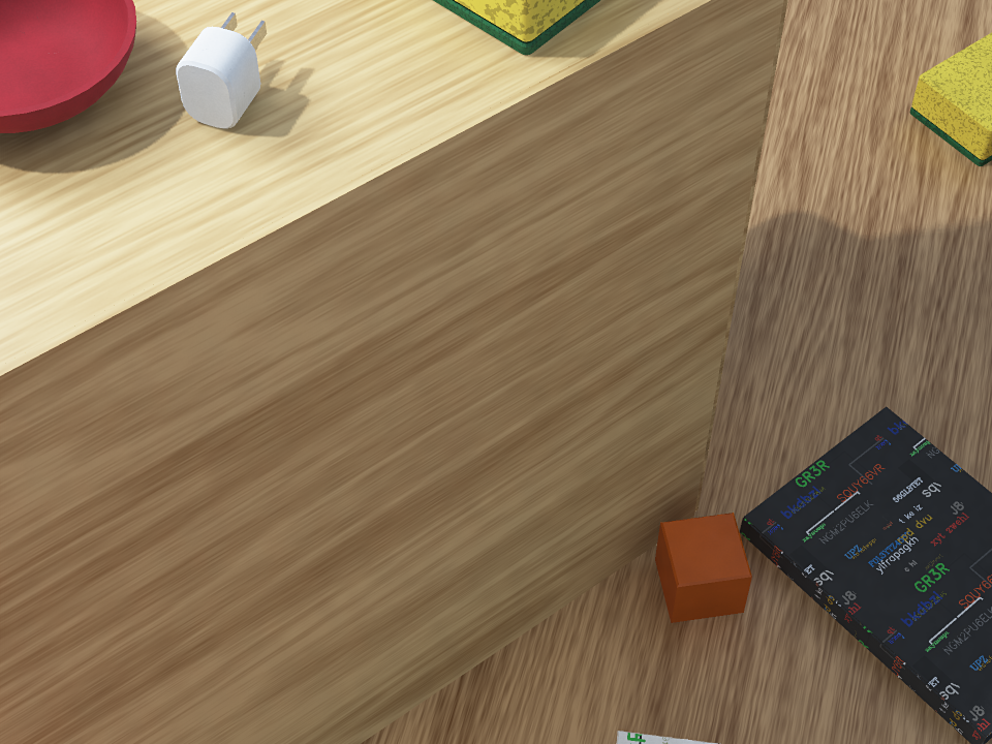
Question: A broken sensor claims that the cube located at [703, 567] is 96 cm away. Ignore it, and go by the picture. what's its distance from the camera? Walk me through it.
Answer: Real size ≈ 5.6 cm
Edges: (658, 573), (747, 561)
Apparent size = √((747 − 658)² + (573 − 561)²) = 90 px
Focal length ≈ 1700 px
Depth = focal length × real size ÷ apparent size = 1700 × 5.6 ÷ 90 = 105.8 cm
